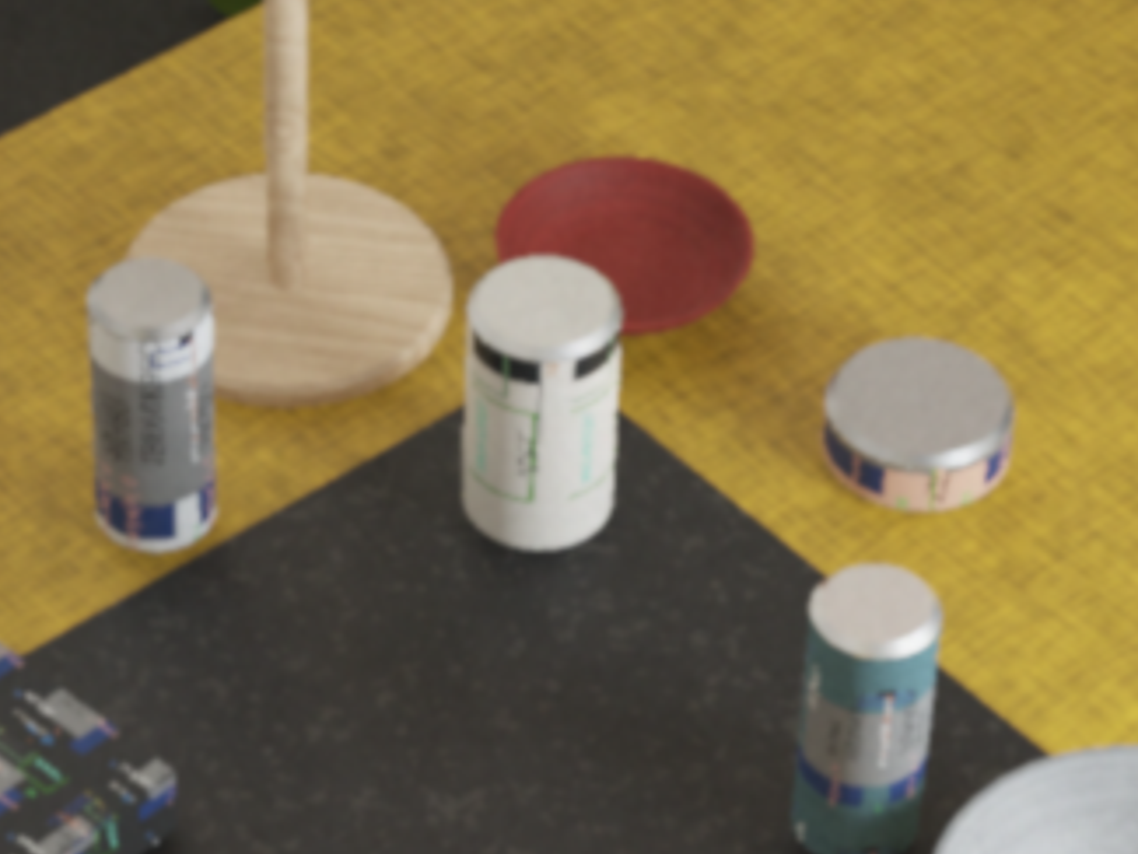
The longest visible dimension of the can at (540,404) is 13 cm.
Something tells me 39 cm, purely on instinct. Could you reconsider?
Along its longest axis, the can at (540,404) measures 13 cm.
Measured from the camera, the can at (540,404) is 236 cm away.
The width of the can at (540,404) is 6 cm.
